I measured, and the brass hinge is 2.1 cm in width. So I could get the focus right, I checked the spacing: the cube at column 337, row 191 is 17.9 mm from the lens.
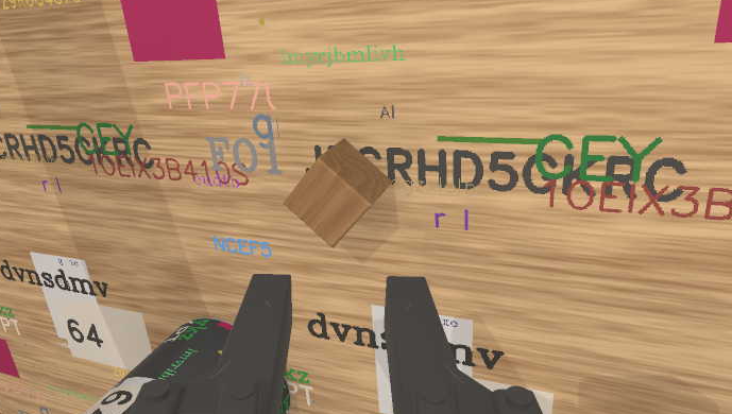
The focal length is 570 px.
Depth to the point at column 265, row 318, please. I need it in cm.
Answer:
About 12.3 cm.
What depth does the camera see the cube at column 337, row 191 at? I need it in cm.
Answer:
About 17.9 cm, going by the photo. Is 17.9 mm a typo?
